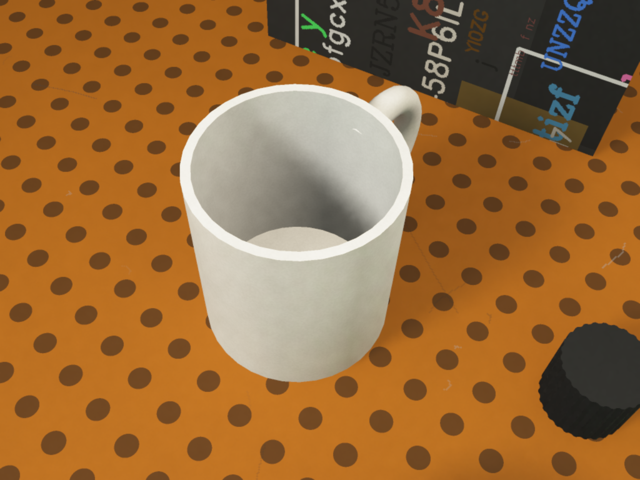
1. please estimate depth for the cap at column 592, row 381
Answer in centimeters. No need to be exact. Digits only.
23
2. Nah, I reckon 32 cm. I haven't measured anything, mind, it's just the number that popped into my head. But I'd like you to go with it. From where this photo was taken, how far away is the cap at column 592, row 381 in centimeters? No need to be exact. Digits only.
23
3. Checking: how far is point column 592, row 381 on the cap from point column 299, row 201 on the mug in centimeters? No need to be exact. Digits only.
12
